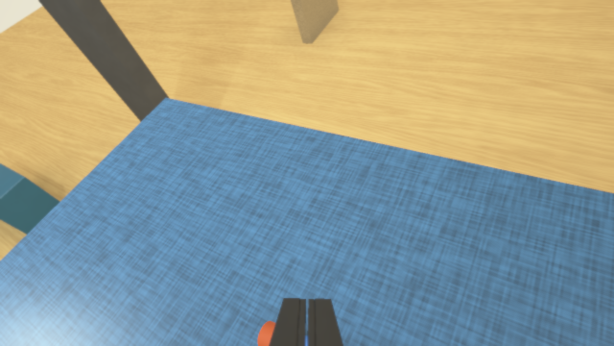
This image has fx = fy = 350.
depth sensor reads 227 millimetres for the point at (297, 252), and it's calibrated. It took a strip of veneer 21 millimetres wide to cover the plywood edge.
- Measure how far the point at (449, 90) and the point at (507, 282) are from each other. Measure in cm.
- About 113.8 cm.
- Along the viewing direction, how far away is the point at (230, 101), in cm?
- About 149.6 cm.
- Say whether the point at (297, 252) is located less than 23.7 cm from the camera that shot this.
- Yes.
